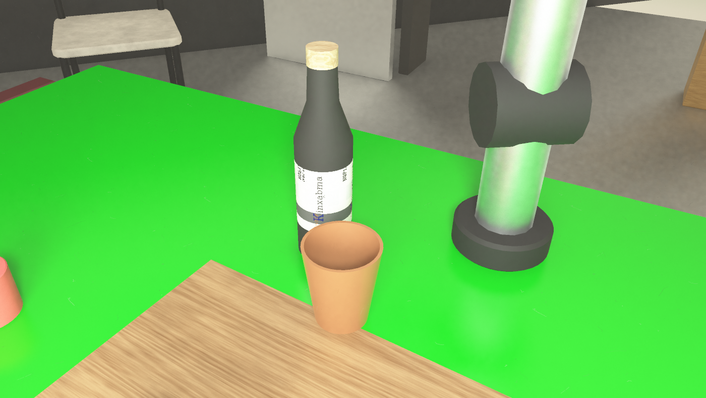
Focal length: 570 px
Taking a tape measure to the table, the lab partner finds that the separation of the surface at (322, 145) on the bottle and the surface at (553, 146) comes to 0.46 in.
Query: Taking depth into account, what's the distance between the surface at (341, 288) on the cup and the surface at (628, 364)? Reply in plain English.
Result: Around 10.5 in.
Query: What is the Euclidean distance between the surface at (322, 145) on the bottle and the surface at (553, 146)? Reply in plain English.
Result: Roughly 81.4 in. The 0.46 in figure must have the wrong number or unit.
